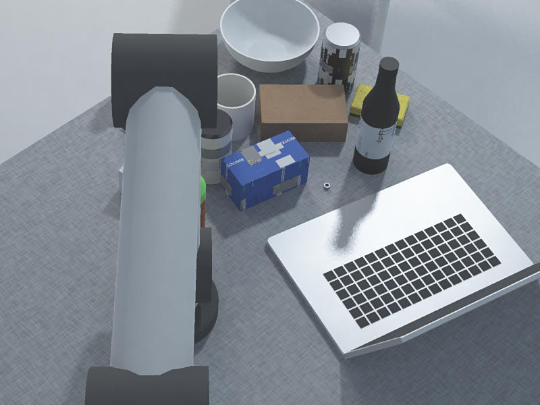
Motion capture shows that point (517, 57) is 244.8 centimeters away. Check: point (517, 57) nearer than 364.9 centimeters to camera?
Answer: Yes.
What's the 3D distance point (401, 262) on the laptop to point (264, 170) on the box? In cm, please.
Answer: Approx. 21 centimeters.
